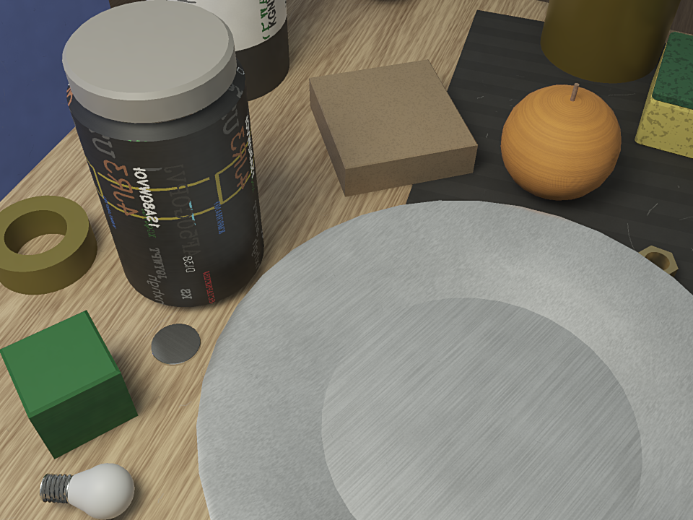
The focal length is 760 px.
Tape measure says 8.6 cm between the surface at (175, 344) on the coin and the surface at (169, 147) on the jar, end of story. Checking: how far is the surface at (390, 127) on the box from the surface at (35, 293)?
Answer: approximately 16.7 cm
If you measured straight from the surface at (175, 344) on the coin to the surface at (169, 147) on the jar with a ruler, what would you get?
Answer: 8.6 cm
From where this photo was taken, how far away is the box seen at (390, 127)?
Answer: approximately 34.7 cm
